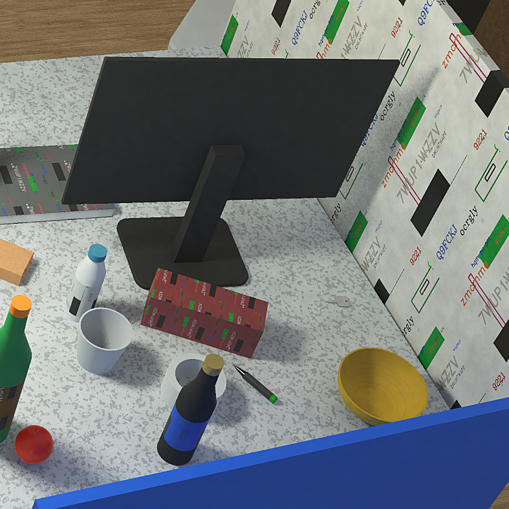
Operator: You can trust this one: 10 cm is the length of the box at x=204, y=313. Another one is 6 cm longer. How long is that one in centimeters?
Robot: 16 cm.
